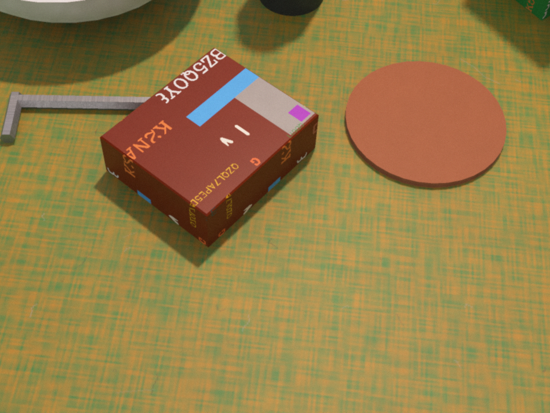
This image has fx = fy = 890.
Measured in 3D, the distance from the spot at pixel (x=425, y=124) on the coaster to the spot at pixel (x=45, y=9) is 8.6 inches.
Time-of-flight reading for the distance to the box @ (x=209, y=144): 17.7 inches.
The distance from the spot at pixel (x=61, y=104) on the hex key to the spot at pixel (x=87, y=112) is 0.6 inches.
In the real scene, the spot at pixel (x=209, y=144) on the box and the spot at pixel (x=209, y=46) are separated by 4.1 inches, point to point.
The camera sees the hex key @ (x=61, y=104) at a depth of 19.4 inches.
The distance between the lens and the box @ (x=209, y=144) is 17.7 inches.
